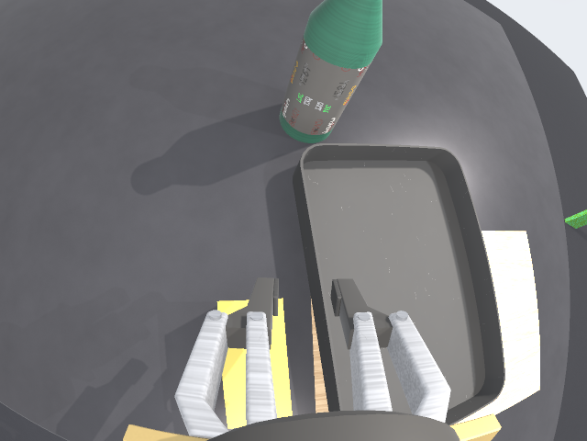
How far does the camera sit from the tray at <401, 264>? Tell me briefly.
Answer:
About 0.27 m from the camera.
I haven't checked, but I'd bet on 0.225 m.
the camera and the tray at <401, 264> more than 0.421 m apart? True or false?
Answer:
false
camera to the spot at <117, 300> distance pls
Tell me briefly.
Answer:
Somewhere near 0.211 m.
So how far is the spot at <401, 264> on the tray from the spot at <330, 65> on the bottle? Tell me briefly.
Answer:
About 0.184 m, straight-line.
